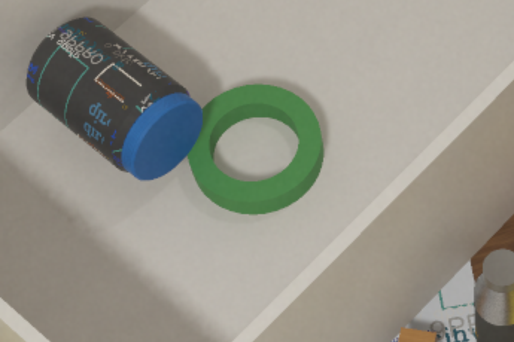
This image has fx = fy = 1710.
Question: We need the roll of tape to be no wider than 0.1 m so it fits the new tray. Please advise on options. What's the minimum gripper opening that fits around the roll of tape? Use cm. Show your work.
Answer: Depth ≈ 144.8 cm
Edges: (191, 149), (322, 149)
Span in the image = 322 - 191 = 131 px
Actual span = depth * span in the image / focal length = 144.8 * 131 / 1710 = 11.1 cm
